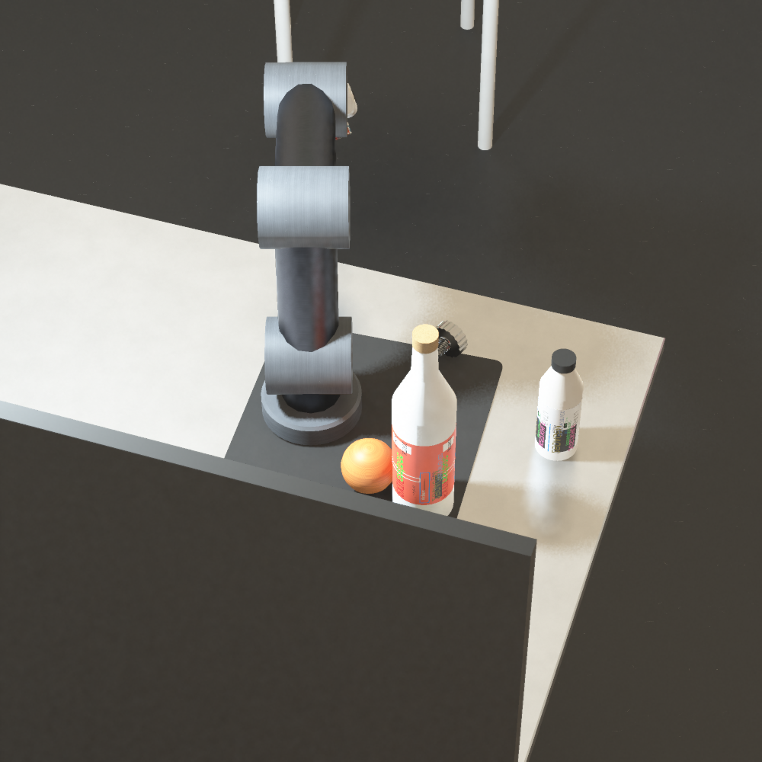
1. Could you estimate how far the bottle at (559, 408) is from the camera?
2.4 m
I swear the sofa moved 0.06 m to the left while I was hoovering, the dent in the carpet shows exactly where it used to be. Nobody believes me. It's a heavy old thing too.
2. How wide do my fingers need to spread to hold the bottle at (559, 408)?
0.05 m
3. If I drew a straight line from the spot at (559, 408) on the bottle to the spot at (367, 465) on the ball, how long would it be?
0.25 m
